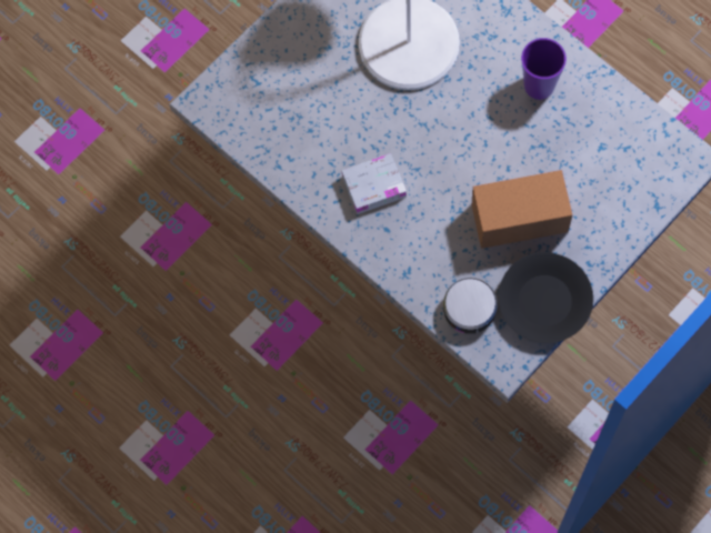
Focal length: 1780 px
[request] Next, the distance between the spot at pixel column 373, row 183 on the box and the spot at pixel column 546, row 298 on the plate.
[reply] 0.33 m.
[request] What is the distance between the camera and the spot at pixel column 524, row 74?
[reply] 2.88 m.
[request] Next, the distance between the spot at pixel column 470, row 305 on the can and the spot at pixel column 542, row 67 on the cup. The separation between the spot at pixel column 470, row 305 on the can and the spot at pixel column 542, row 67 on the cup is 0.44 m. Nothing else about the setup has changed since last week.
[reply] 0.44 m.
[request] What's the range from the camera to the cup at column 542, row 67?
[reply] 2.97 m.
